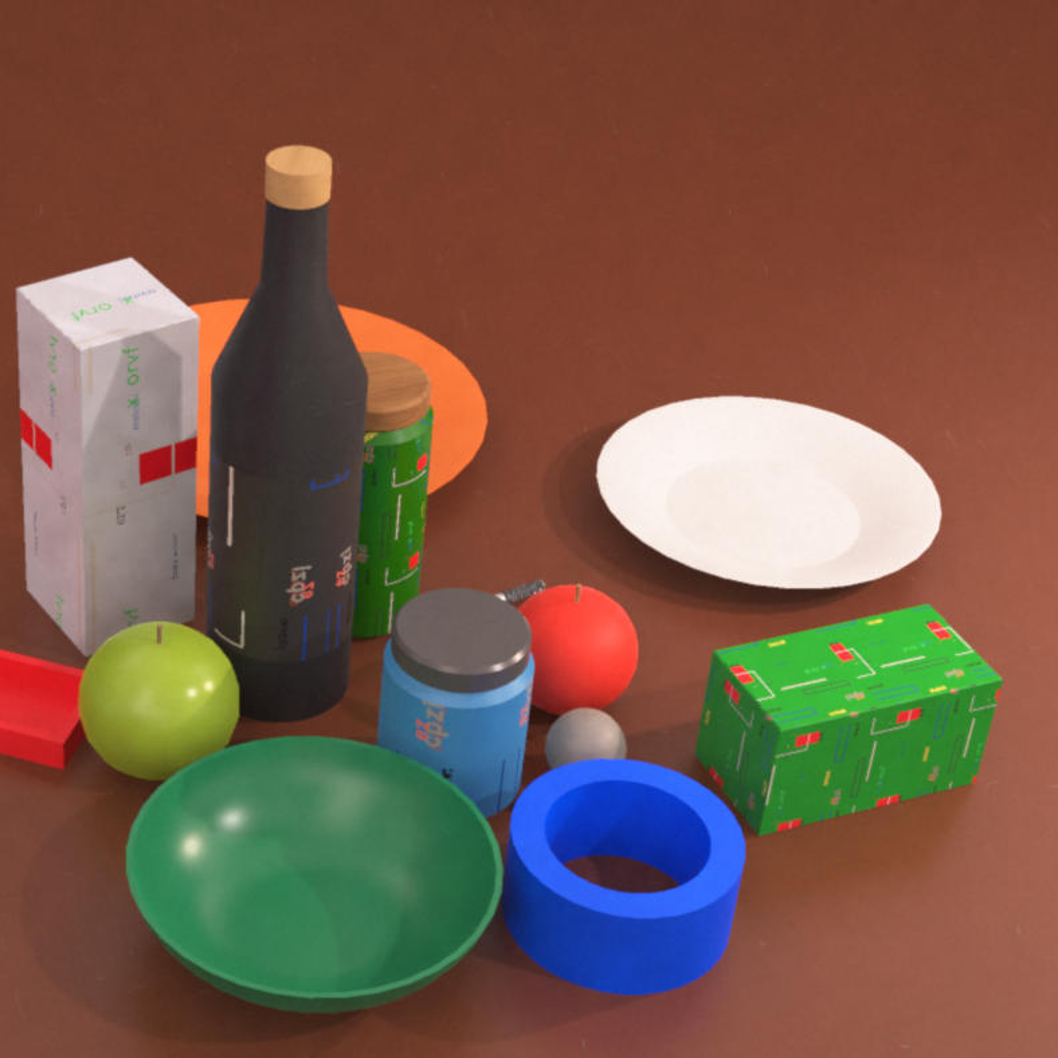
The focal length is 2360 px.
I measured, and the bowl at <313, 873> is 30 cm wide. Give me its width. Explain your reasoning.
Real span = 30.0 cm (given)
Answer: 30.0 cm
